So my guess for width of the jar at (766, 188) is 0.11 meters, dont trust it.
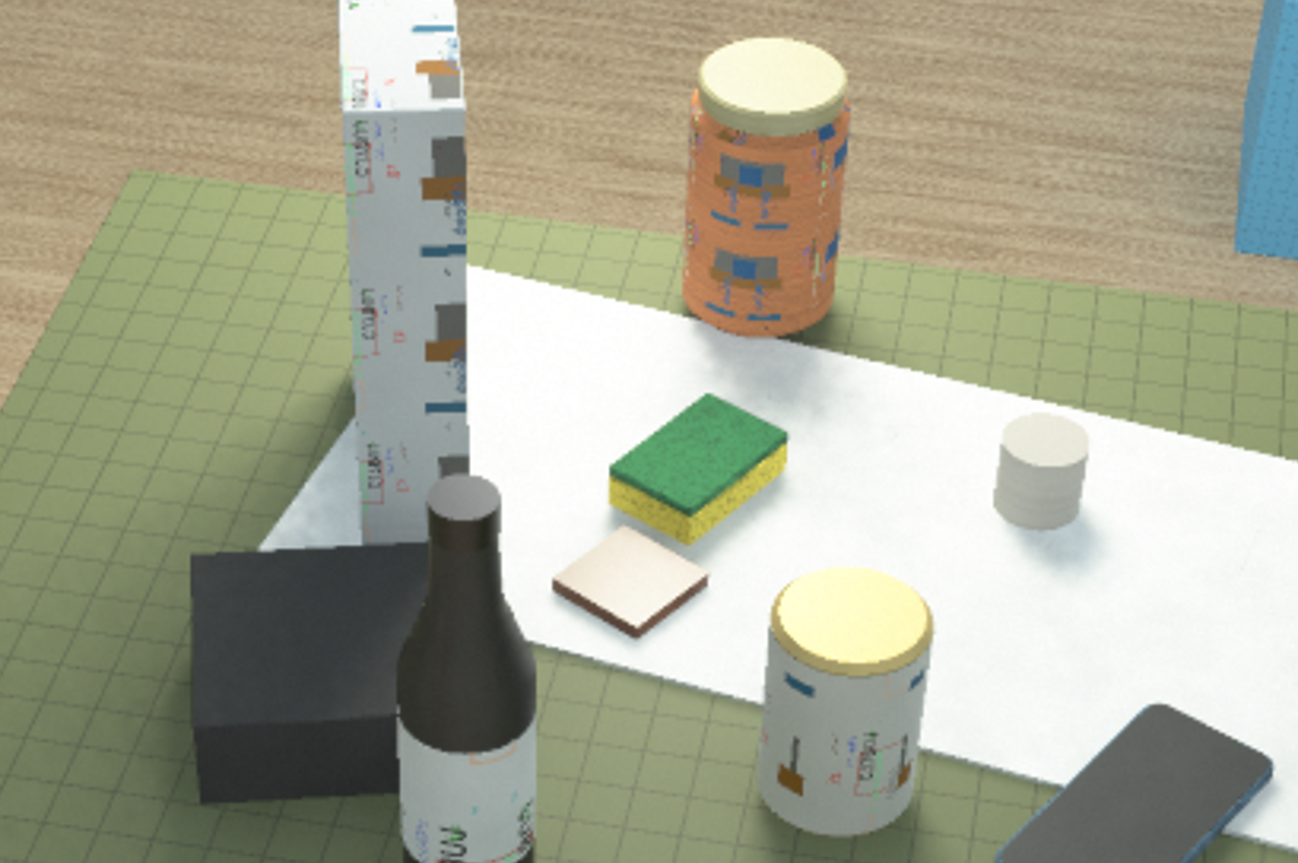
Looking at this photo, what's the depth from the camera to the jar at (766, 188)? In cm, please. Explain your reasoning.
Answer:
True size ≈ 8.2 cm
Opposite edges: (690, 184), (842, 192)
Apparent size = √((842 − 690)² + (192 − 184)²) = 152 px
Focal length ≈ 2980 px
Distance from the camera = focal length × true size ÷ apparent size = 2980 × 8.2 ÷ 152 = 160.8 cm
